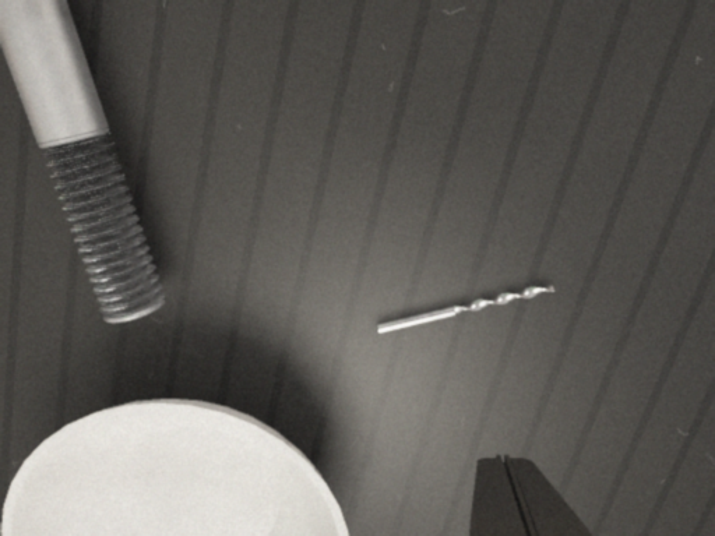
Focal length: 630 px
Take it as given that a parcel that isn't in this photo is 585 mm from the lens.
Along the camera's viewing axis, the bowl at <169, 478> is 231 mm out.
